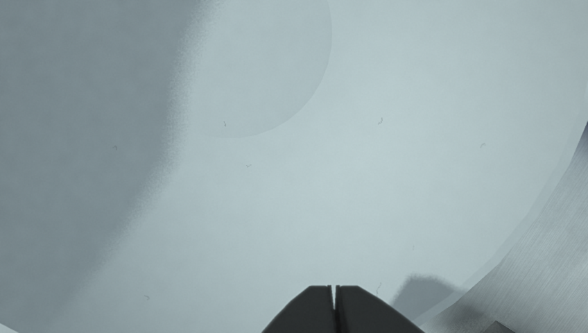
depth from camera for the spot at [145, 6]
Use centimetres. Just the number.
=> 15.3
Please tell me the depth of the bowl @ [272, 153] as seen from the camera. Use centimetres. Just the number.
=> 17.3
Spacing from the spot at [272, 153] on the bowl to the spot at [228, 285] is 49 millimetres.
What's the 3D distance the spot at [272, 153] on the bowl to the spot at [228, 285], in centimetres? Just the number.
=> 4.9
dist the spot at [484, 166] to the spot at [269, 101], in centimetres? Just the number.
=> 7.5
